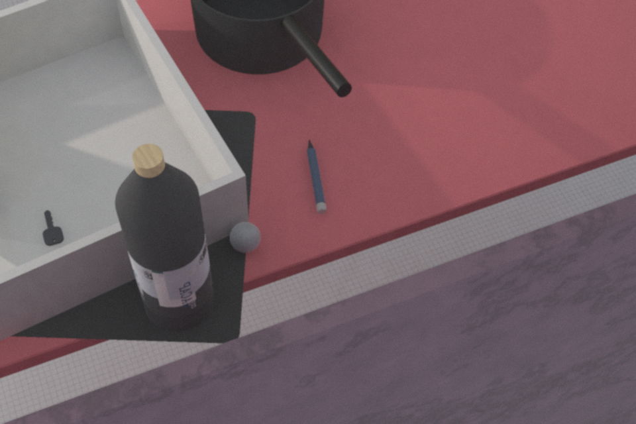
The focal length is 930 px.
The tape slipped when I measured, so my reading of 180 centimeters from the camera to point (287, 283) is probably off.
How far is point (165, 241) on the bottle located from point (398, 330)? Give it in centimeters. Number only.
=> 27.2
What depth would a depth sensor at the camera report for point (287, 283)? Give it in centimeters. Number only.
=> 218
